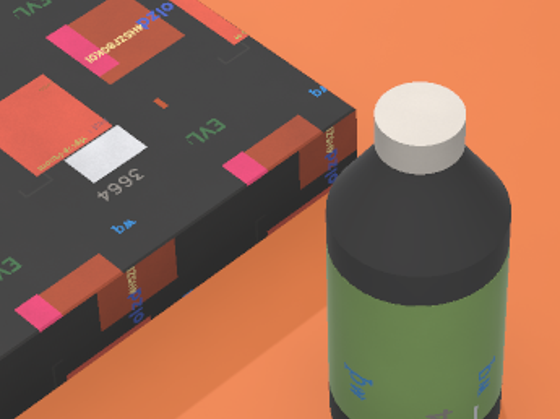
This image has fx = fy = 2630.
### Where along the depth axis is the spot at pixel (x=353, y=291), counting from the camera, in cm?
88.5 centimetres.

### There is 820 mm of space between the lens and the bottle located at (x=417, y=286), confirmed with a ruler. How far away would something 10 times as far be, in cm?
820 centimetres.

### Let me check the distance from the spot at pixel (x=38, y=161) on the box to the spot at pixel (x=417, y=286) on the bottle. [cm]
18.4 centimetres.

